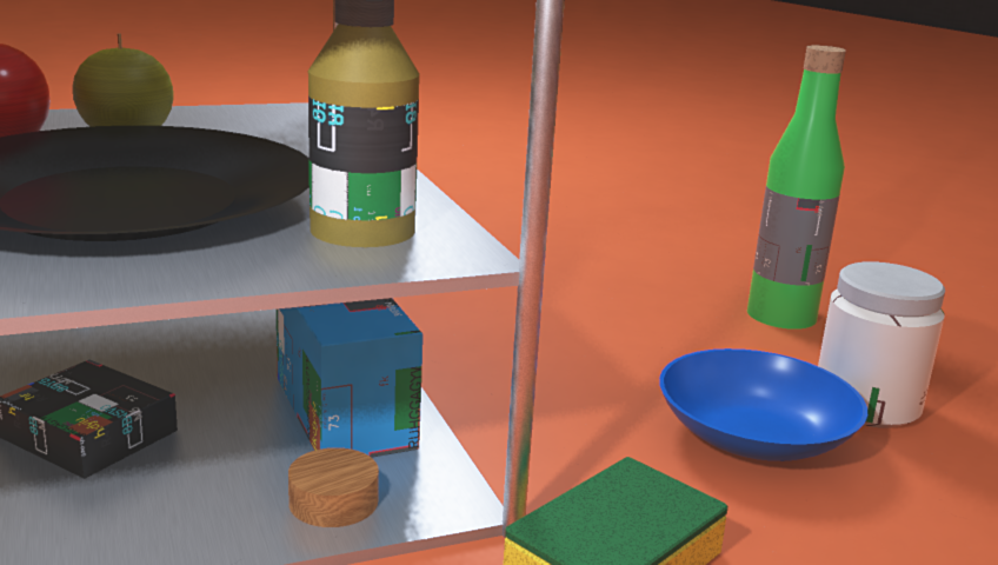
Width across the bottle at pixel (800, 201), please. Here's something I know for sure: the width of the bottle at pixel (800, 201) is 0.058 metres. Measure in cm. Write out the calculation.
True size = 5.8 cm, as given
No estimate is needed, so the answer is 5.8 cm.
